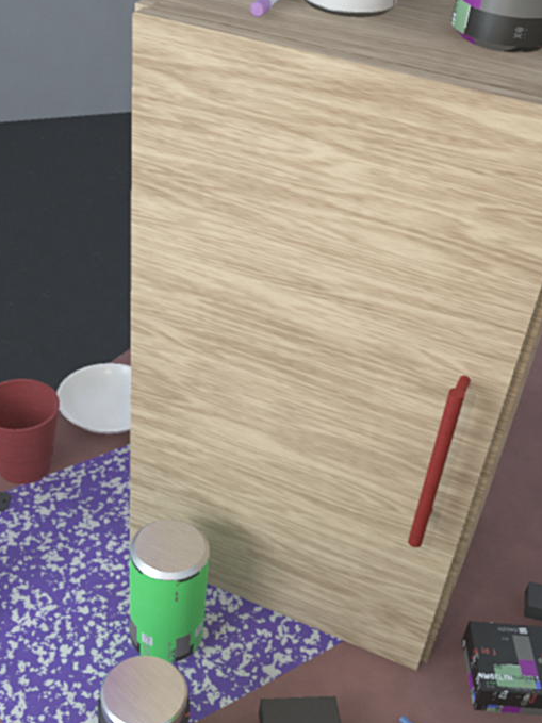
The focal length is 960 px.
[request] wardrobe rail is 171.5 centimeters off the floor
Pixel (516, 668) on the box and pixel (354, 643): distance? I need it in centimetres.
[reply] Approximately 14.2 centimeters.
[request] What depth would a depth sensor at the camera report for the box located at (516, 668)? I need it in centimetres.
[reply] Roughly 84.3 centimeters from the viewpoint.
